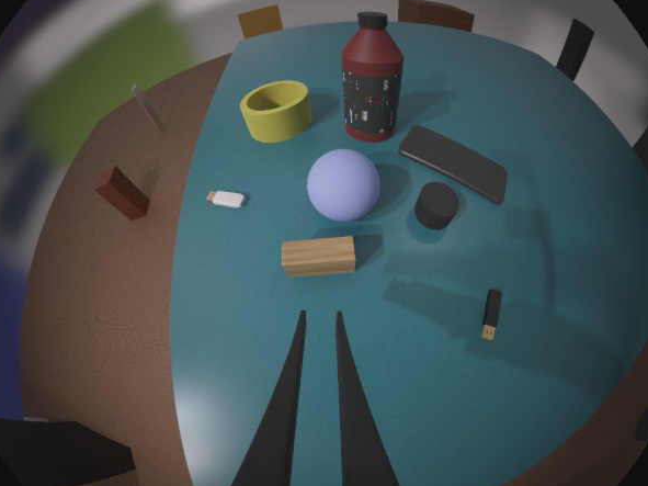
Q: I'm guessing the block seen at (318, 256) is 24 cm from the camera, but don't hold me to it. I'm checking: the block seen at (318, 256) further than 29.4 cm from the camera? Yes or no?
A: No.
